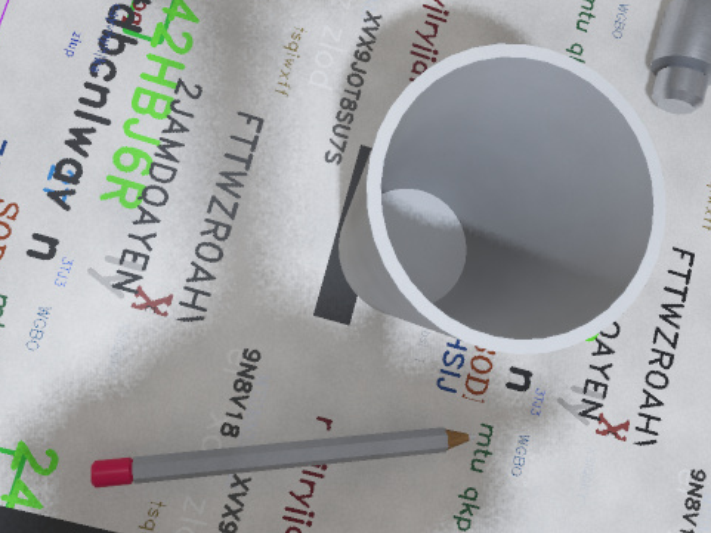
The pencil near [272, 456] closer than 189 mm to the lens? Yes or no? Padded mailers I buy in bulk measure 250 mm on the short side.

No.

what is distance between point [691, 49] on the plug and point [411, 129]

135 mm.

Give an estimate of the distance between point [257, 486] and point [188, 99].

131 mm.

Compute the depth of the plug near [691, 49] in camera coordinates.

282 mm.

